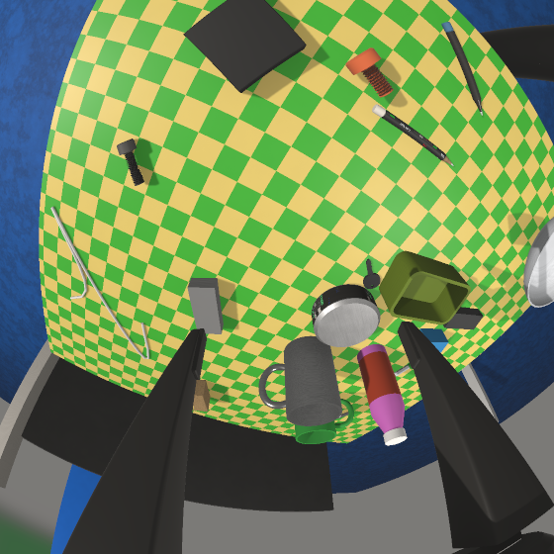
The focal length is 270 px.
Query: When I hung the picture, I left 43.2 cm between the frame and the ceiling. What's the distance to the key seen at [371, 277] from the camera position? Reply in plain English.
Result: The depth at the key seen at [371, 277] is 31.8 cm.
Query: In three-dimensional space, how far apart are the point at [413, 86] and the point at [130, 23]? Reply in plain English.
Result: The Euclidean distance from the point at [413, 86] to the point at [130, 23] measures 27.7 cm.
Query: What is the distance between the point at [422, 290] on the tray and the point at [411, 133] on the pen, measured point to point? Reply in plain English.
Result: The point at [422, 290] on the tray and the point at [411, 133] on the pen are 20.7 cm apart.
